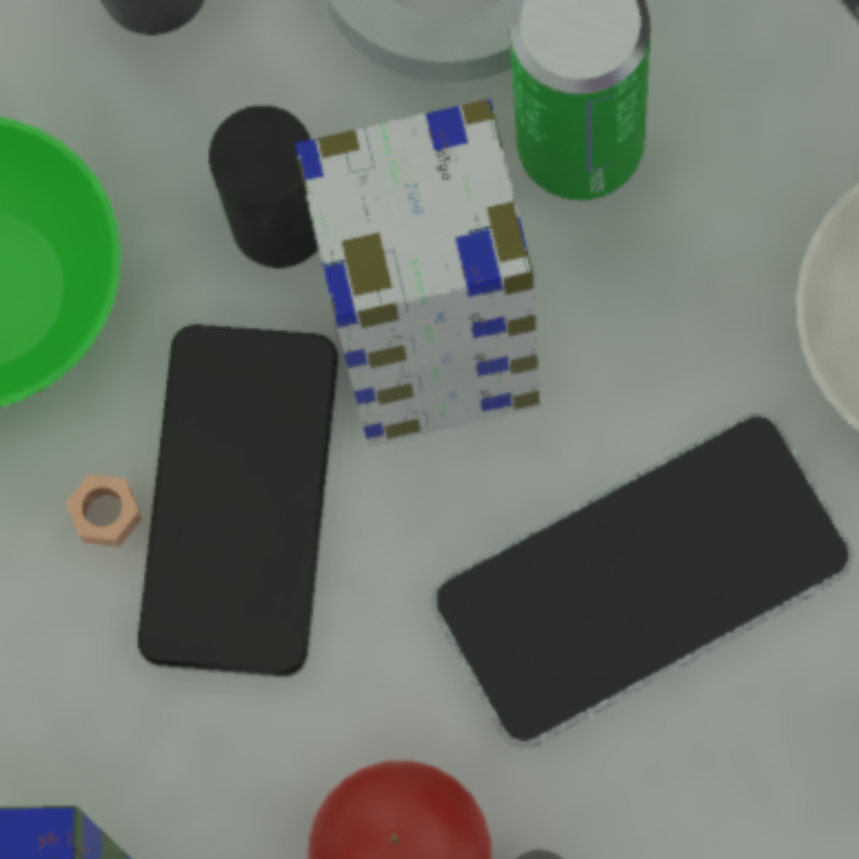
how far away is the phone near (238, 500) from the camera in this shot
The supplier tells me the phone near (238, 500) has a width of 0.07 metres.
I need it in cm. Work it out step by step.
Physical size ≈ 7.0 cm, as given
Endpoints: (154, 491), (322, 508)
Size in pixels = sqrt((322 - 154)^2 + (508 - 491)^2) = 169 px
Focal length ≈ 3310 px
Depth = focal length * physical size / size in pixels = 3310 * 7.0 / 169 = 137.1 cm
